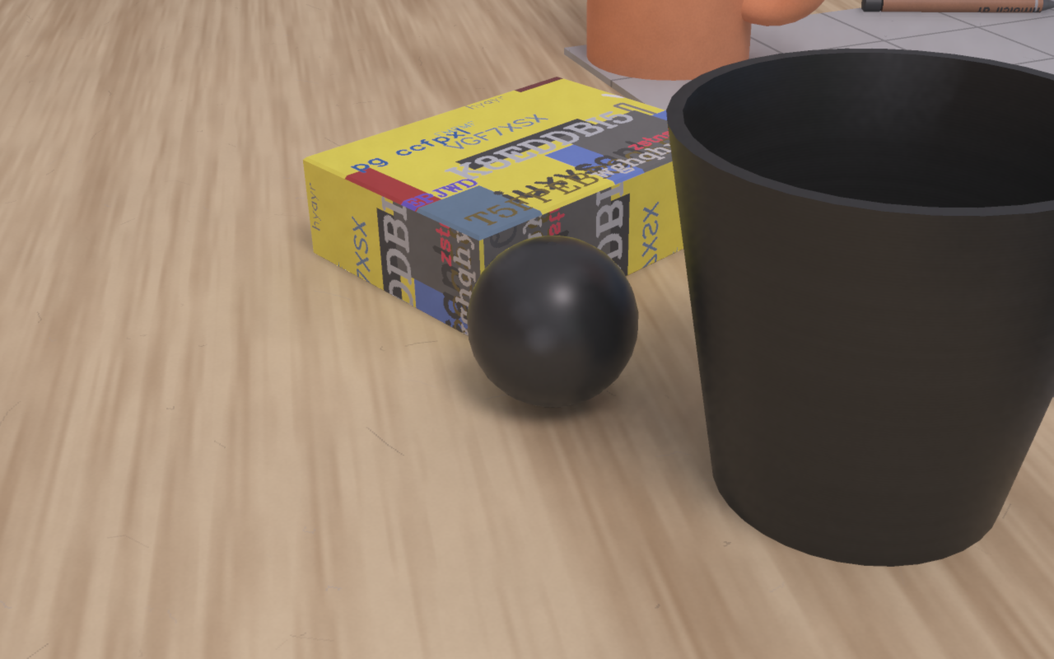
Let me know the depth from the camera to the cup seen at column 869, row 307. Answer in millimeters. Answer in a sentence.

The depth of the cup seen at column 869, row 307 is 194 mm.

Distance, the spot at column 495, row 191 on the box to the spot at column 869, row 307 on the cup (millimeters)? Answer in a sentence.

The vector from the spot at column 495, row 191 on the box to the spot at column 869, row 307 on the cup has a length of 138 mm.

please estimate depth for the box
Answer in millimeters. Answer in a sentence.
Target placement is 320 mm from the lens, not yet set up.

The range from the camera to the box is 312 mm.

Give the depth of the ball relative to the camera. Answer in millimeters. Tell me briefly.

The depth of the ball is 255 mm.

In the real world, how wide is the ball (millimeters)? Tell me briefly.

The width of the ball is 37 mm.

